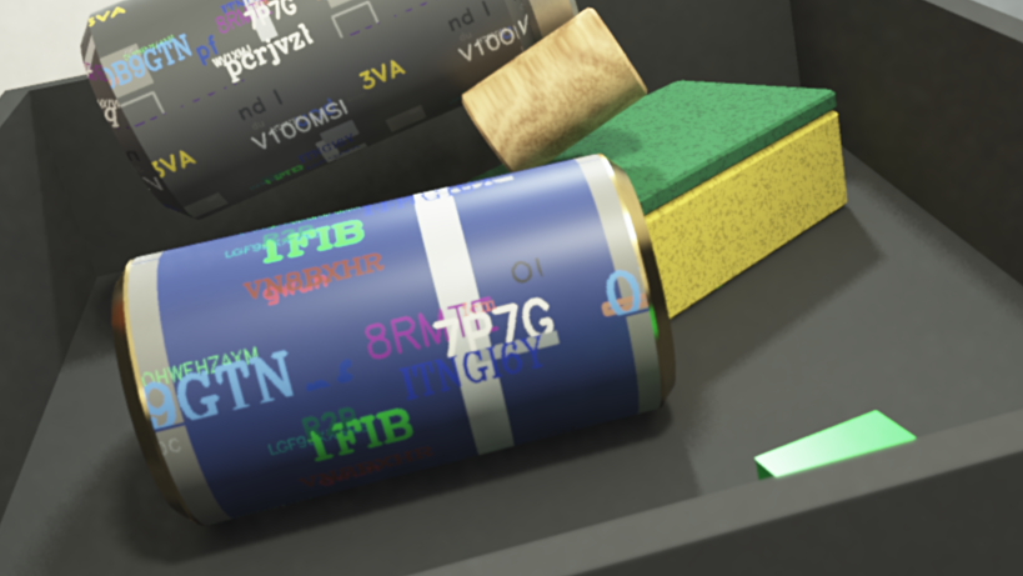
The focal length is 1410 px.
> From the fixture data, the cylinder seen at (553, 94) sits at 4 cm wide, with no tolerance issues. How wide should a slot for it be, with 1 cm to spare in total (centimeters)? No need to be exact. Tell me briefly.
That comes to 5 cm.
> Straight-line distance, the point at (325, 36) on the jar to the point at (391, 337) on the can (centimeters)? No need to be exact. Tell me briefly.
It comes to 16 cm.
